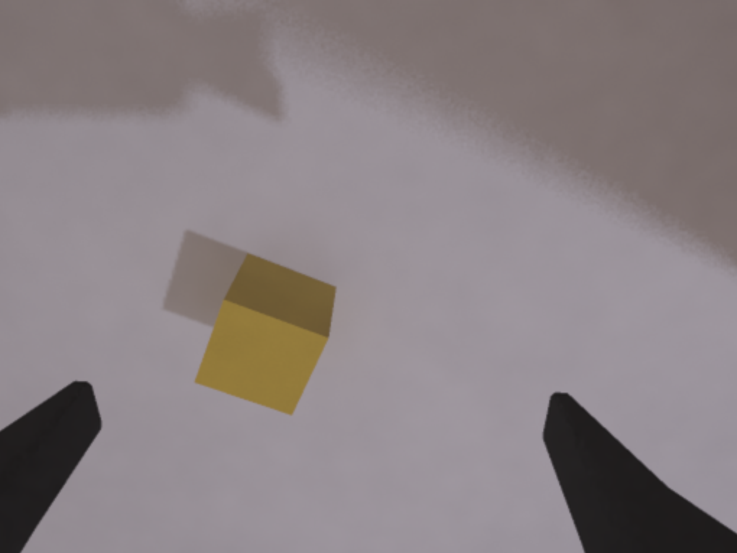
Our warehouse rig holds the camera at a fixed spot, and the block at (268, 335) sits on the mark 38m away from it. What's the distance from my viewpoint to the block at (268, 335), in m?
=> It looks closer to 0.186m, so I'd double-check that 38m.
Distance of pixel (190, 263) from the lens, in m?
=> 0.216m
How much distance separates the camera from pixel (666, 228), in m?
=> 0.206m
